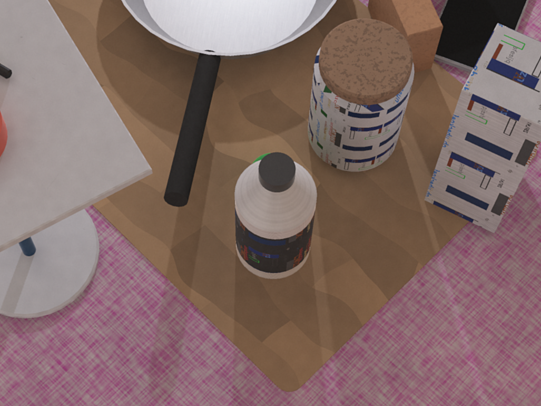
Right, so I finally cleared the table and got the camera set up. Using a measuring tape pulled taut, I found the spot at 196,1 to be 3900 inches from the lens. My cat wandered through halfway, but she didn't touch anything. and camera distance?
I think there's been a mix-up: it looks like 45.3 inches, not 3900 inches.
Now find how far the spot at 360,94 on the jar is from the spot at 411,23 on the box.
5.7 inches or so.
